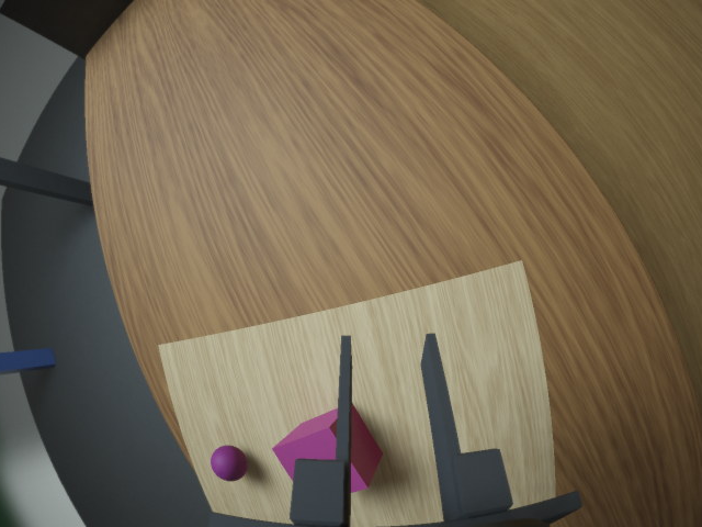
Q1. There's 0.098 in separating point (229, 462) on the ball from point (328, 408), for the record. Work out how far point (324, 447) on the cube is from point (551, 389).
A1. Estimated: 7.4 in.

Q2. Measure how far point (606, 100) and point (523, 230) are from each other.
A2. It's about 12.6 in.

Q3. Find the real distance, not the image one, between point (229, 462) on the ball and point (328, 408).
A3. I think there's been a mix-up: it looks like 4.7 in, not 0.098 in.

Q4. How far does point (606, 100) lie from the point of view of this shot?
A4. 12.7 in from the camera.

